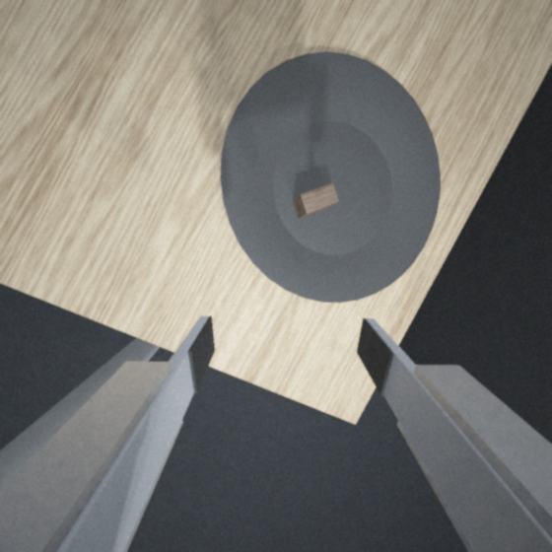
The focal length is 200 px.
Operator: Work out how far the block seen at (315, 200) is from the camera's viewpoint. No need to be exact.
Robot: ~20 cm.
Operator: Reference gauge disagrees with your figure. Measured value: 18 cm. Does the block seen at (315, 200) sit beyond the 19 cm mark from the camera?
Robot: No.
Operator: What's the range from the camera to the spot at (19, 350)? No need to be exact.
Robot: ~69 cm.
